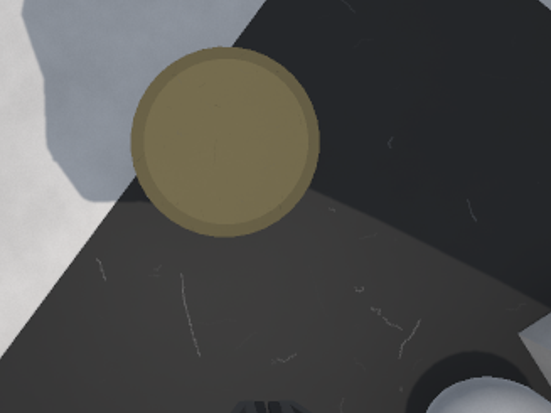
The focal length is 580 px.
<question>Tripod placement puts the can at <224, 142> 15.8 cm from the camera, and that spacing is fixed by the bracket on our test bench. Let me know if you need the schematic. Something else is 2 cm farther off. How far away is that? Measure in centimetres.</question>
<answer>17.8 cm</answer>
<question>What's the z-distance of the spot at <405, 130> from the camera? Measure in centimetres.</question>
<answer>30.4 cm</answer>
